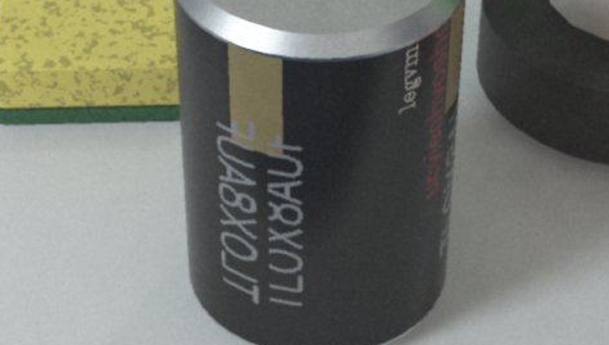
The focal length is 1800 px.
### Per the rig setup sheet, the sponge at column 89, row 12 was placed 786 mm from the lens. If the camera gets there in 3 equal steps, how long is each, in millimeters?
262 mm

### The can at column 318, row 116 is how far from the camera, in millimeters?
592 mm

